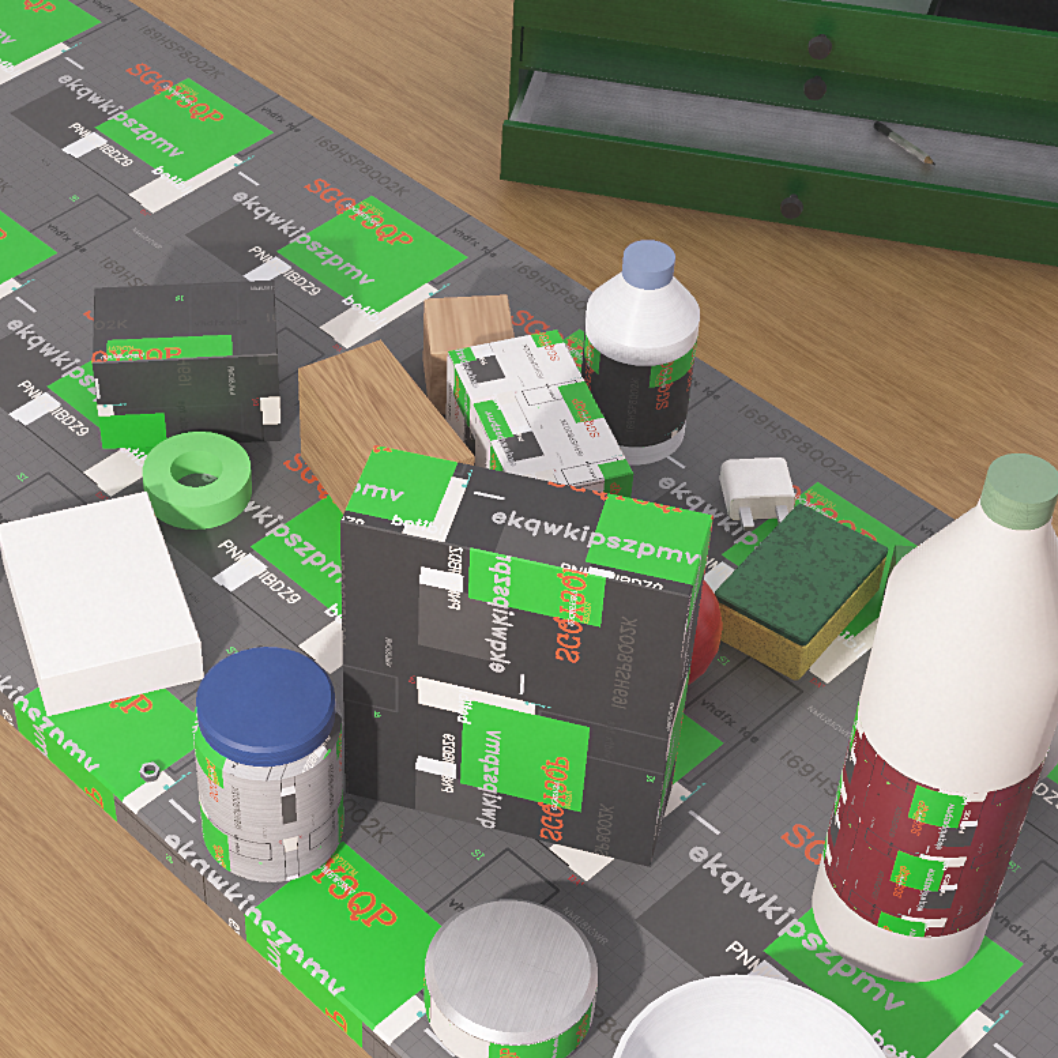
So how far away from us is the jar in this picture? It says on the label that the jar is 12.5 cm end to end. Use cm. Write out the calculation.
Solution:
Real size ≈ 12.5 cm, as given
Endpoints: (264, 647), (272, 881)
Apparent size = √((272 - 264)² + (881 - 647)²) = 234 px
Focal length ≈ 2270 px
Depth = focal length · real size / apparent size = 2270 · 12.5 / 234 = 121.3 cm
